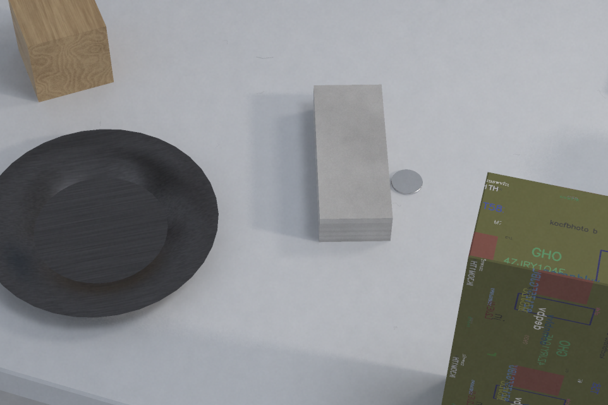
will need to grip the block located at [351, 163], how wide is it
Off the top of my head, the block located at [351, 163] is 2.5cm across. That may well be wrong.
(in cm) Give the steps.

Depth ≈ 100.3 cm
Opposite edges: (315, 164), (387, 161)
Apparent size = √((387 − 315)² + (164 − 161)²) = 72 px
Focal length ≈ 1410 px
True size = depth × apparent size ÷ focal length = 100.3 × 72 ÷ 1410 = 5.1 cm
